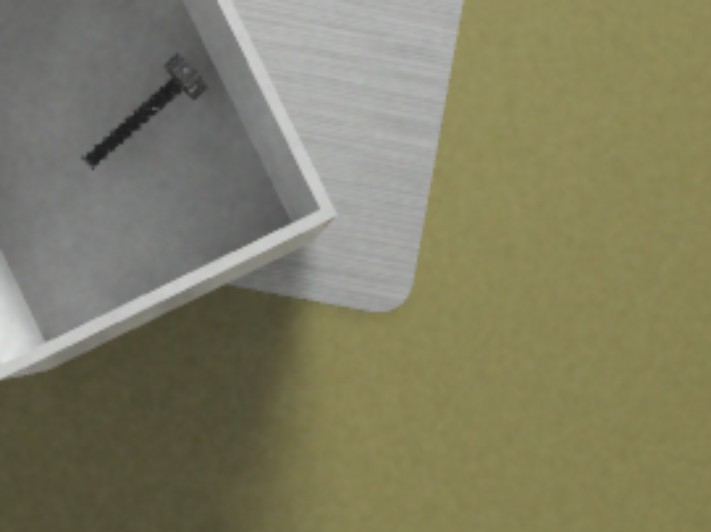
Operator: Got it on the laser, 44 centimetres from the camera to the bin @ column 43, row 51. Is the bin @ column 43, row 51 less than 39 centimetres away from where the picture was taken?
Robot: No.
